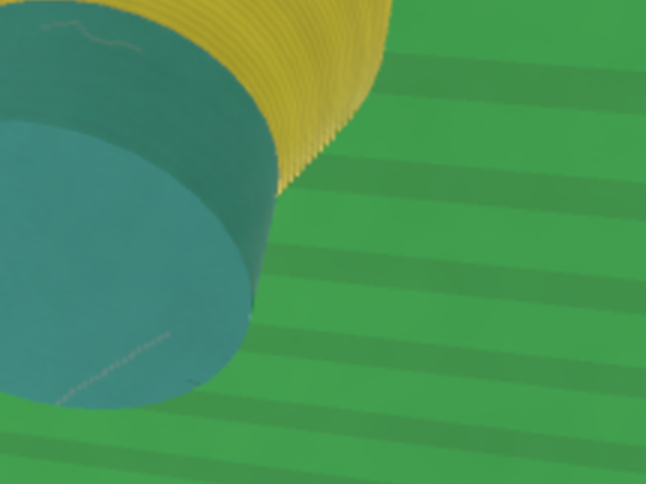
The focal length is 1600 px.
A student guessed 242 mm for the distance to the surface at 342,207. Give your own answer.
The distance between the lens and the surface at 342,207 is 250 mm.
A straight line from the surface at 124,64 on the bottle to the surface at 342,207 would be 142 mm long.
